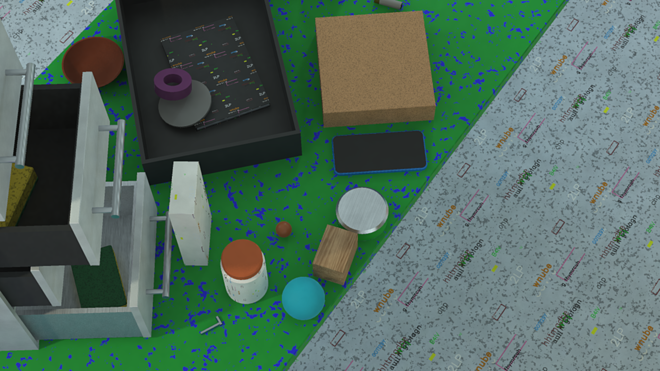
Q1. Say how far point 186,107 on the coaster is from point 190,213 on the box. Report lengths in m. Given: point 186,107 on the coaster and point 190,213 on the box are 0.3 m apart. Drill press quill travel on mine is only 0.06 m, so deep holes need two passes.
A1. 0.3

